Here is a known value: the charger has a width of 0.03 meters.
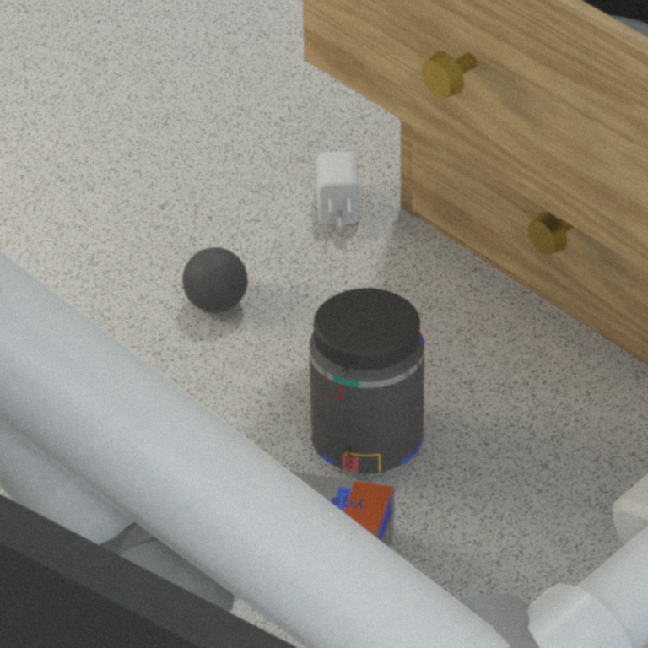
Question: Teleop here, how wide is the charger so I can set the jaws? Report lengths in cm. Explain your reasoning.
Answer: Physical size = 3.0 cm (given)
So the width is 3.0 cm.
